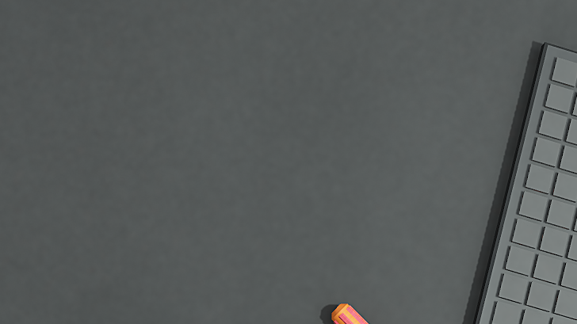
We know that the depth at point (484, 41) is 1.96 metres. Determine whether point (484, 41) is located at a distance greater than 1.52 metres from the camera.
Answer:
yes
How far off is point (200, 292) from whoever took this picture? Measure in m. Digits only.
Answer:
1.88
